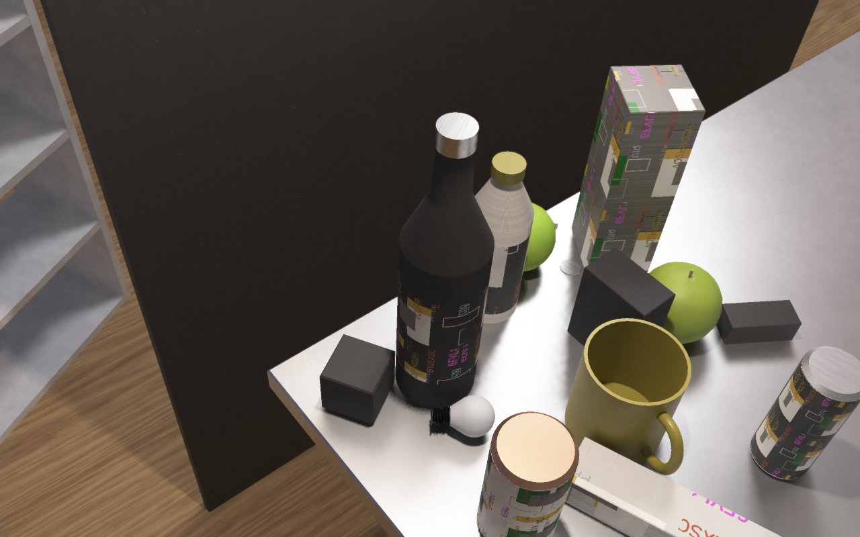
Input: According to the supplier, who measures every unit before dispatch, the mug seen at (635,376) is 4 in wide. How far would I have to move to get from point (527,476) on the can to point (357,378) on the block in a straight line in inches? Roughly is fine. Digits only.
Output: 9
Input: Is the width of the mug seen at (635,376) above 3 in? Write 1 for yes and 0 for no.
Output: 1
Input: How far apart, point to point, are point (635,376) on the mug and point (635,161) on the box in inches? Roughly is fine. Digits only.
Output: 9
